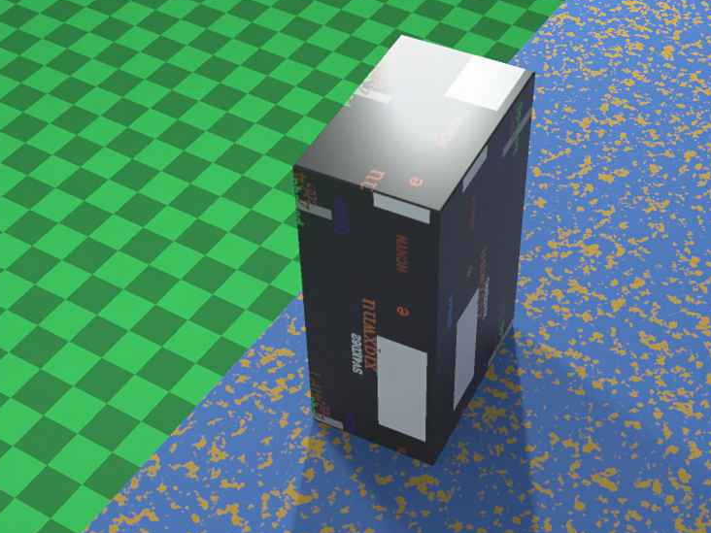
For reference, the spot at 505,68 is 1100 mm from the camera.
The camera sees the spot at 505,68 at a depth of 1100 mm.
